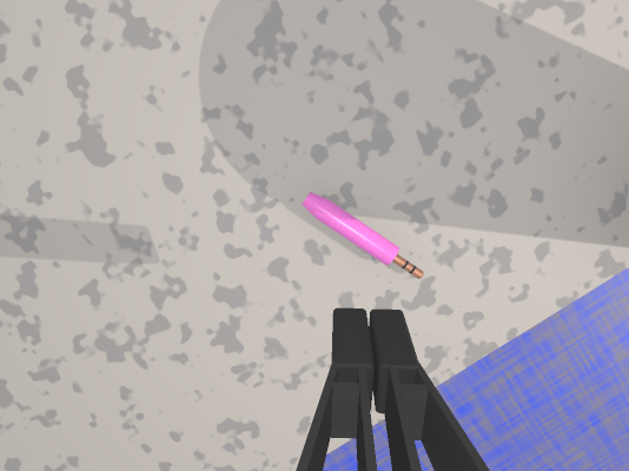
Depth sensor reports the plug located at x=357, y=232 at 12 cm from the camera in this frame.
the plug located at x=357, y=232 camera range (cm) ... 12
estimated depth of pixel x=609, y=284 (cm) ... 13
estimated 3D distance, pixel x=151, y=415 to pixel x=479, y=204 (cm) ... 14
